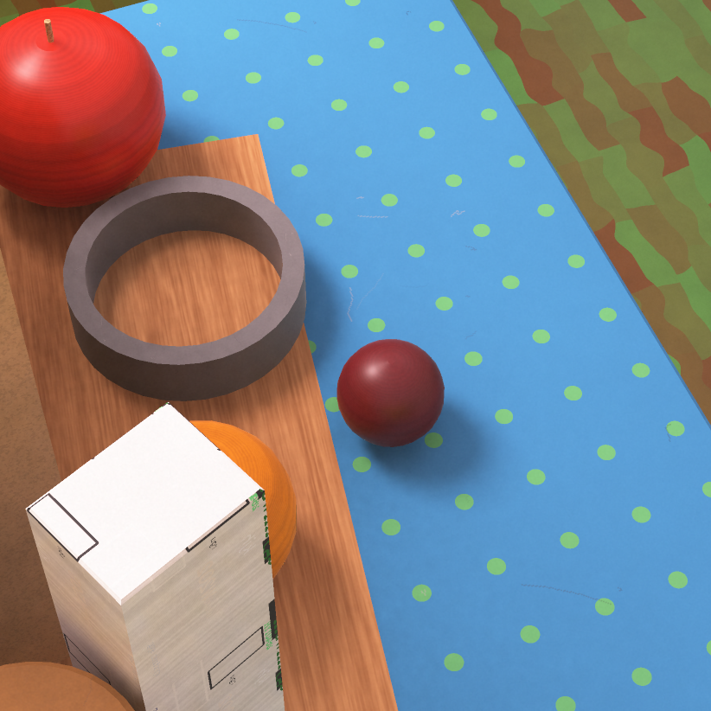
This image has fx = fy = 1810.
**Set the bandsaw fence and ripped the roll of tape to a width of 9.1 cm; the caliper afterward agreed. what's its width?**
9.1 cm

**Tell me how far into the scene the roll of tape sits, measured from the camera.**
73 cm

